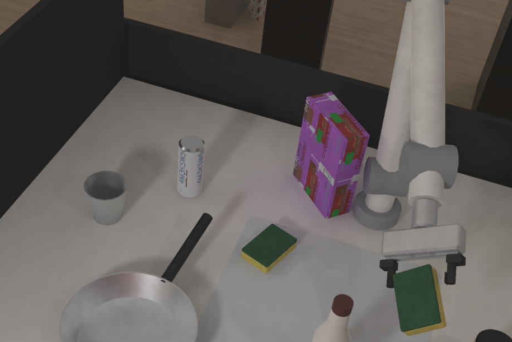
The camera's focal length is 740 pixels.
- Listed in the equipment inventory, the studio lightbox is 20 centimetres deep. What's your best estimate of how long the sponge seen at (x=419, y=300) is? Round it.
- Around 10 centimetres long.
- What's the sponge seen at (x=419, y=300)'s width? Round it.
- Maybe 7 centimetres.
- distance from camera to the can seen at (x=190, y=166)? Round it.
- Depth: 151 centimetres.
